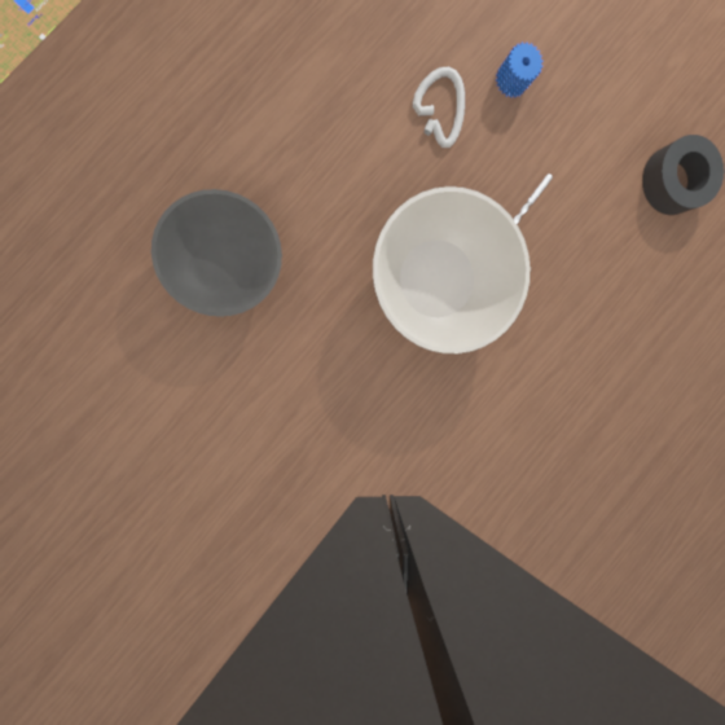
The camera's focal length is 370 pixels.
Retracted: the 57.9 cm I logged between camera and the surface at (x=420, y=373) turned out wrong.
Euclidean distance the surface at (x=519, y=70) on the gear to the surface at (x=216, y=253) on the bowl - 26.4 cm
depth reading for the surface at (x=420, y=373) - 30.3 cm
